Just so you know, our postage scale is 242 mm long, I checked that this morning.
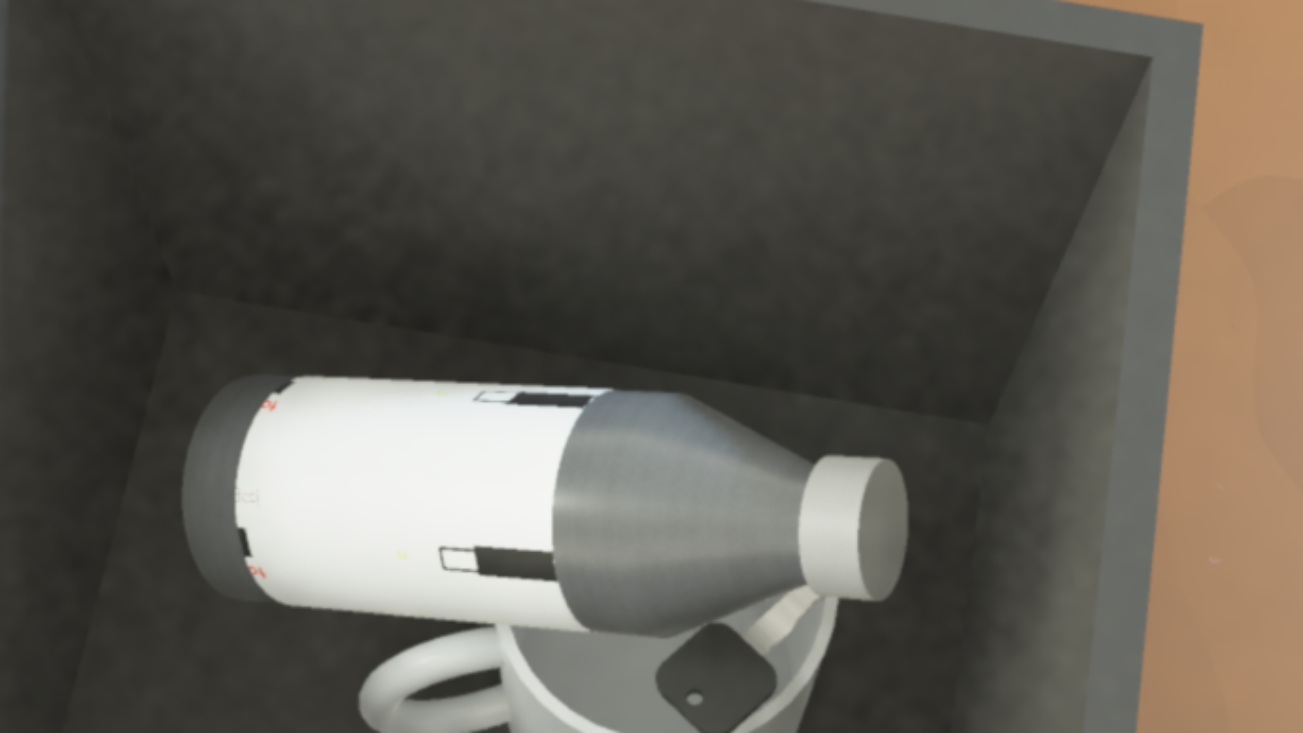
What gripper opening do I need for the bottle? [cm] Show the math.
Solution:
Depth ≈ 52.7 cm
Edge pixels: (537, 626), (553, 388)
Size in pixels = sqrt((553 - 537)^2 + (626 - 388)^2) = 239 px
Focal length ≈ 2400 px
Physical size = depth * size in pixels / focal length = 52.7 * 239 / 2400 = 5.2 cm
